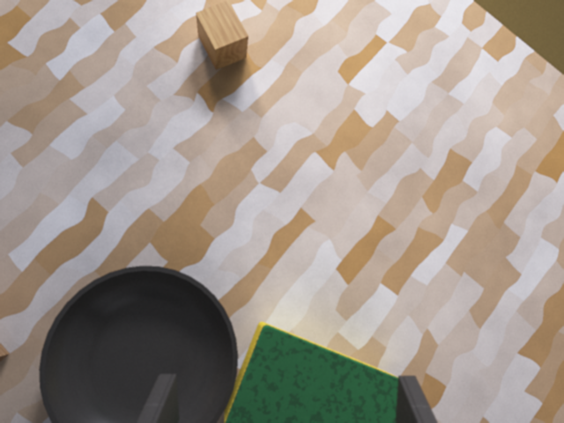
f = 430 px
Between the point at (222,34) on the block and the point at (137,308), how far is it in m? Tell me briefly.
Estimated: 0.185 m.
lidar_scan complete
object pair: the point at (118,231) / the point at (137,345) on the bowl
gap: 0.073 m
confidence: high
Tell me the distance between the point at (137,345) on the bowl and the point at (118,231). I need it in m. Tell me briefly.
It comes to 0.073 m.
